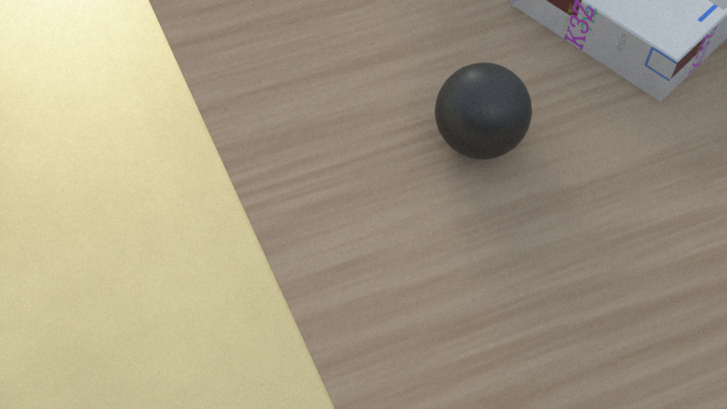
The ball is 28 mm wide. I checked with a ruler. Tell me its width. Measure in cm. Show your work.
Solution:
Physical span = 2.8 cm (your figure)
So the width is 2.8 cm.
